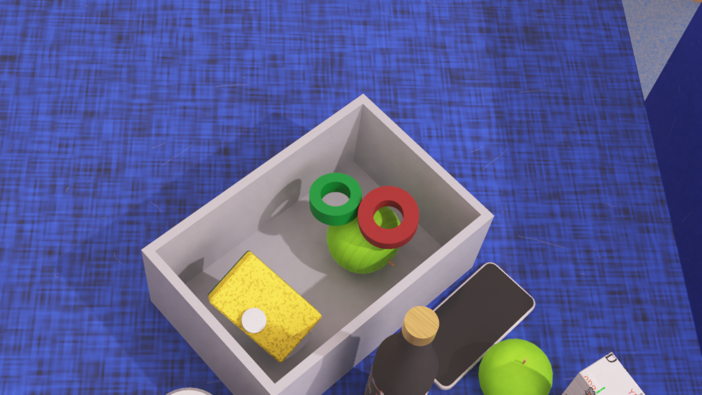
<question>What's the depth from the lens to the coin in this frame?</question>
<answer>102.5cm</answer>
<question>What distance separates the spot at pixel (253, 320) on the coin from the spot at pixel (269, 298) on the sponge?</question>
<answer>2.7cm</answer>
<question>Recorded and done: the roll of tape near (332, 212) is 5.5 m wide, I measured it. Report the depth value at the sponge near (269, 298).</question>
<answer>103.1cm</answer>
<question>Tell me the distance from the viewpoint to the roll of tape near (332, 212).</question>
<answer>107.6cm</answer>
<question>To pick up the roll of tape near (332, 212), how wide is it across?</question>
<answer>It looks closer to 5.5cm, so I'd double-check that 5.5 m.</answer>
